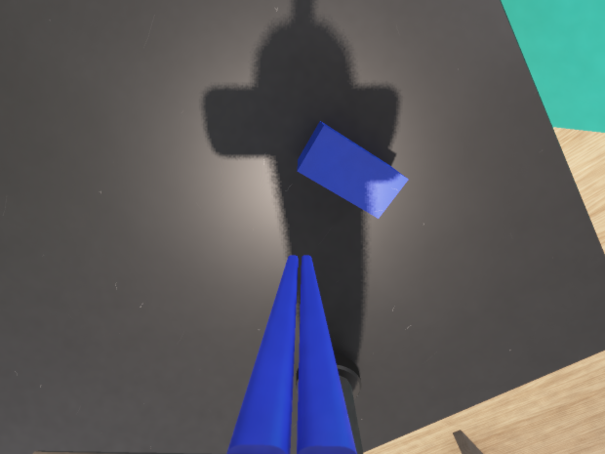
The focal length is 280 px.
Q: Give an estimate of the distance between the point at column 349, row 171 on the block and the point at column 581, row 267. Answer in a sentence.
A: The segment joining the point at column 349, row 171 on the block and the point at column 581, row 267 has a length of 31 cm.
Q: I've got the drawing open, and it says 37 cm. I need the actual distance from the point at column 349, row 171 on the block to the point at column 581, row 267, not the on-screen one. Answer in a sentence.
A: The vector from the point at column 349, row 171 on the block to the point at column 581, row 267 has a length of 37 cm.
